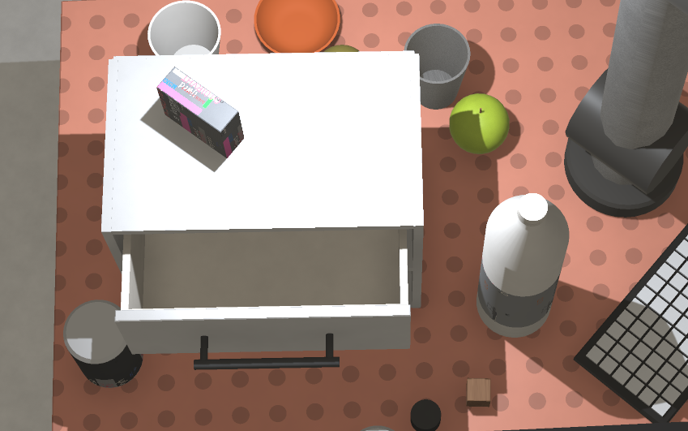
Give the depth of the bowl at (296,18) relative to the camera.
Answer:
Its depth is about 7 feet.
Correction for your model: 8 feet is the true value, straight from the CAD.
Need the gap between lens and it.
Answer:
From what you told me, 8 feet.
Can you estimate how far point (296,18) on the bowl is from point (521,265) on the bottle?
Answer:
It comes to 2 feet.
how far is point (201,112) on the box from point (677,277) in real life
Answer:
It comes to 2 feet.
